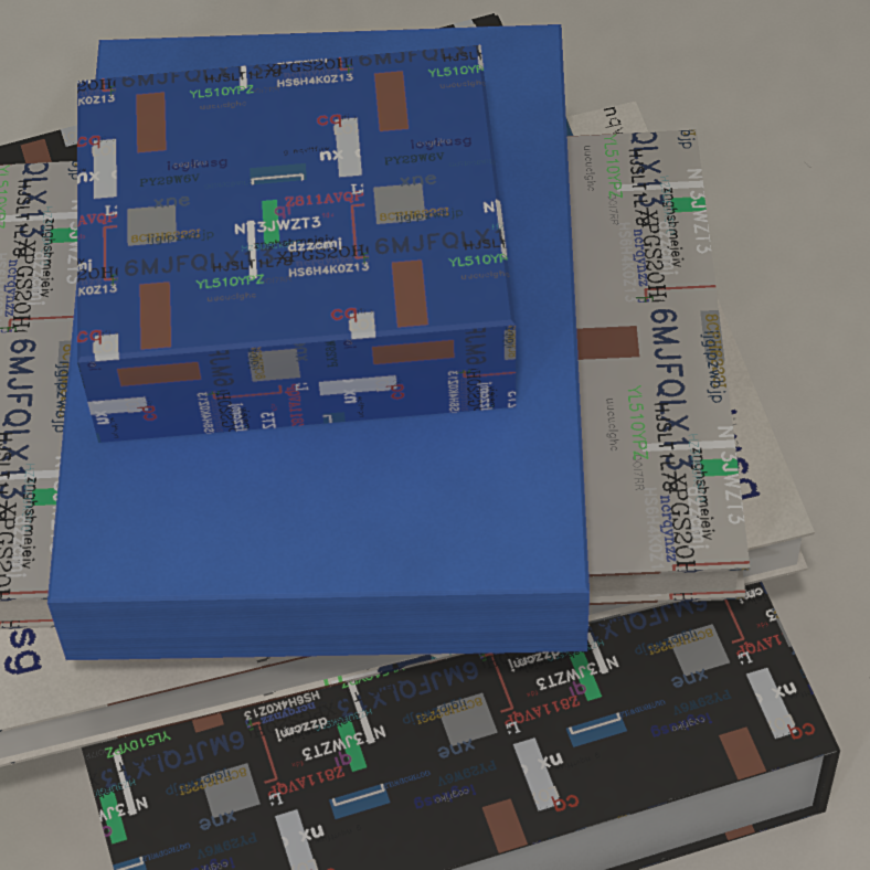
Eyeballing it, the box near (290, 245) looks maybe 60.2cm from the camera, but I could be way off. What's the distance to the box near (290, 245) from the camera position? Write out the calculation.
True span ≈ 8.6 cm
Endpoints: (77, 262), (502, 225)
Apparent span = sqrt((502 - 77)^2 + (262 - 225)^2) = 427 px
Focal length ≈ 2440 px
Depth = focal length * true span / apparent span = 2440 * 8.6 / 427 = 49.1 cm
